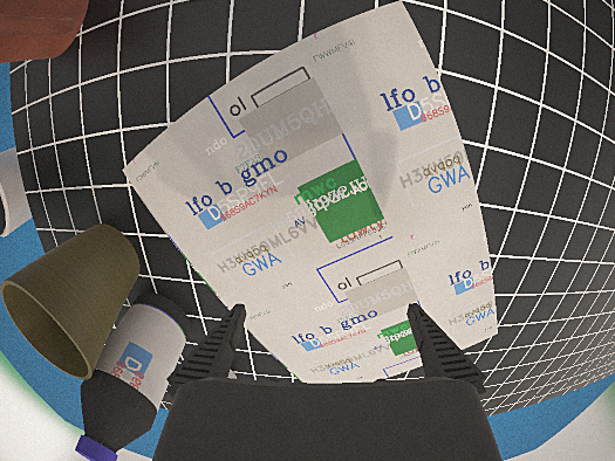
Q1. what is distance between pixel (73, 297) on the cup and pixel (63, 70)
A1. About 0.168 meters apart.

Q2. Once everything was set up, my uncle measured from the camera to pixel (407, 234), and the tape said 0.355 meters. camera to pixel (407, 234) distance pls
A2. That's given as 0.355 meters.

